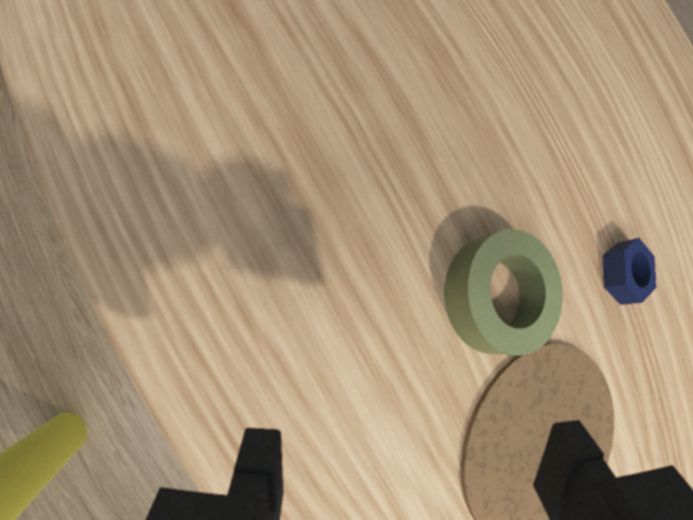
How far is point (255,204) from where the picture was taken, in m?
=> Roughly 0.178 m from the viewpoint.
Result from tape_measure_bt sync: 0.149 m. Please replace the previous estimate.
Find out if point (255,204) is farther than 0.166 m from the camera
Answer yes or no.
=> No.
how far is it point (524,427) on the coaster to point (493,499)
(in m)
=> Straight line: 0.031 m.
